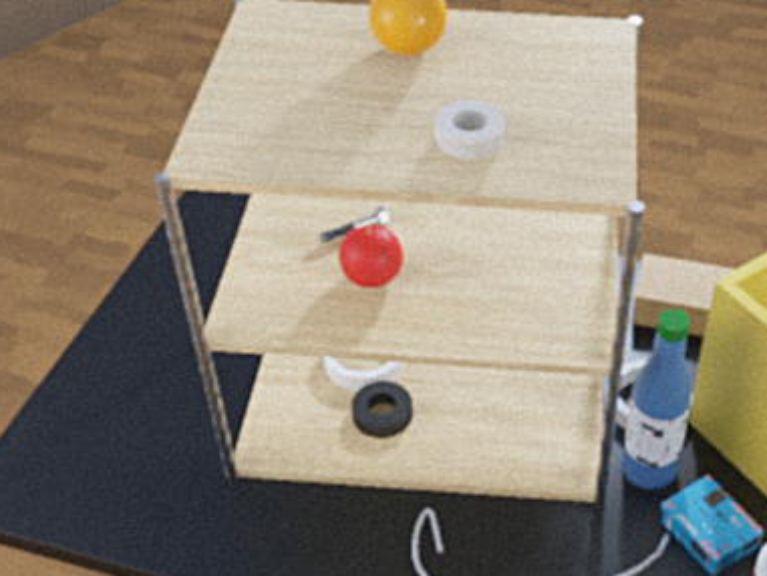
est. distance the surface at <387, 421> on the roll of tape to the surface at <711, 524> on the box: 1.2 ft
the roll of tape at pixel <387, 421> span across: 0.2 ft
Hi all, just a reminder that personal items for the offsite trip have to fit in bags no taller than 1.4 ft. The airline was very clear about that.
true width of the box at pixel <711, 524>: 0.3 ft
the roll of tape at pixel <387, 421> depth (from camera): 4.3 ft
